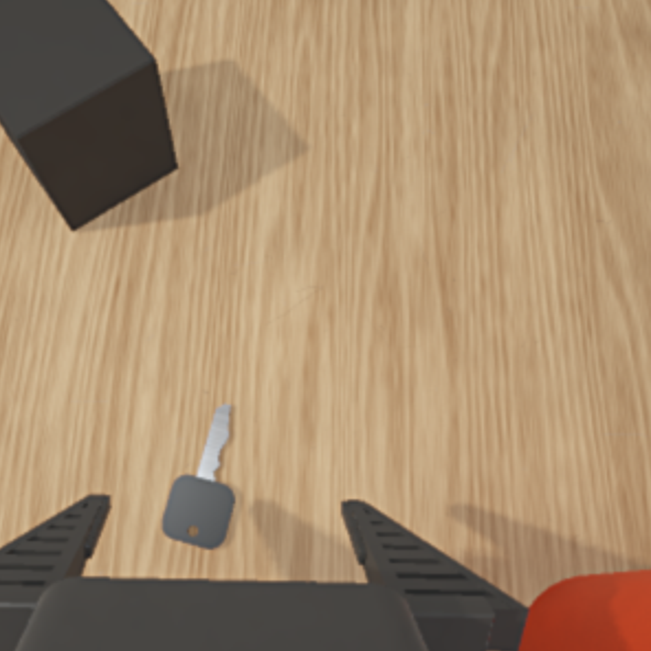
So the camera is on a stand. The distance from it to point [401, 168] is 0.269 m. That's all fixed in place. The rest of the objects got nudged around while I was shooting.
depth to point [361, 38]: 0.296 m
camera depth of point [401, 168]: 0.269 m
